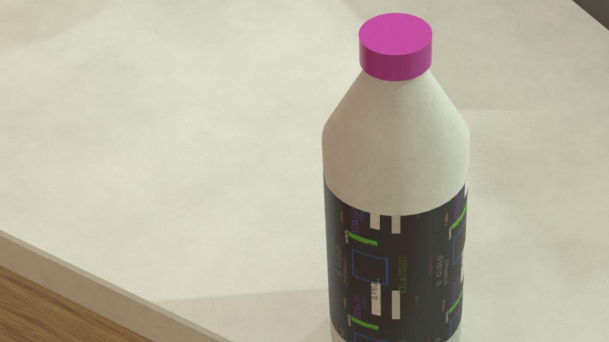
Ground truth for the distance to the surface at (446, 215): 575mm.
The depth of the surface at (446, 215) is 575mm.
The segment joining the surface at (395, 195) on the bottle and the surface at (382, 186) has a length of 7mm.
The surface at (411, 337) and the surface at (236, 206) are 155mm apart.
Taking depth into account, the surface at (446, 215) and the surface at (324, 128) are 65mm apart.
